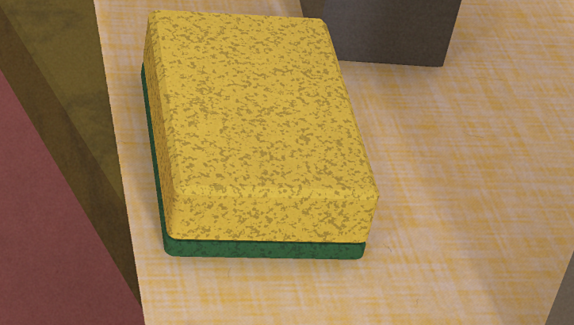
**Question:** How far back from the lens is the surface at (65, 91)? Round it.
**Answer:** 19 inches.

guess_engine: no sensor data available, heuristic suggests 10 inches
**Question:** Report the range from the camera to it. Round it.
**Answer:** 19 inches.

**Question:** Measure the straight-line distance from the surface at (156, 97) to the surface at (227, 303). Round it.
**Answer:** 3 inches.

